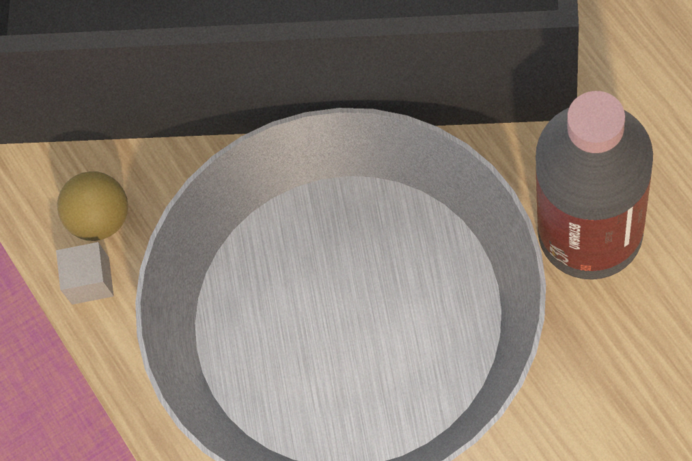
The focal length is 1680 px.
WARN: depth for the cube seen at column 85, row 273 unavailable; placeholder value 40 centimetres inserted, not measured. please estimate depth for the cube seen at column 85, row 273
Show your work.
Real size ≈ 3.1 cm
Opposite edges: (58, 278), (110, 268)
Size in the image = √((110 - 58)² + (278 - 268)²) = 53 px
Depth = focal length · real size / size in the image = 1680 · 3.1 / 53 = 98.3 cm
